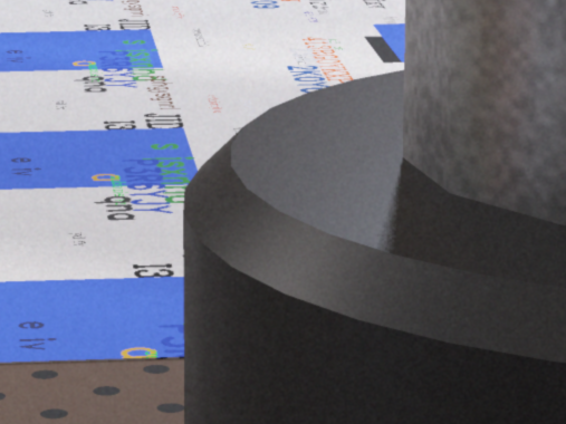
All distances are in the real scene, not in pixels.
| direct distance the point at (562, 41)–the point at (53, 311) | 0.107 m |
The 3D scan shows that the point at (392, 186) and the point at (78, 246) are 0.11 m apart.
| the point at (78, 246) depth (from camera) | 0.3 m |
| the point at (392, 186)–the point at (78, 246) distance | 0.11 m |
